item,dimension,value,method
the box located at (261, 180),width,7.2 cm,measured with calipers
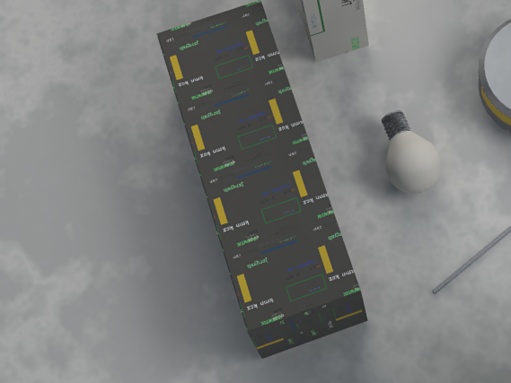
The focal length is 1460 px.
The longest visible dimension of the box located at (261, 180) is 22.5 cm.
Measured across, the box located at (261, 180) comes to 7.2 cm.
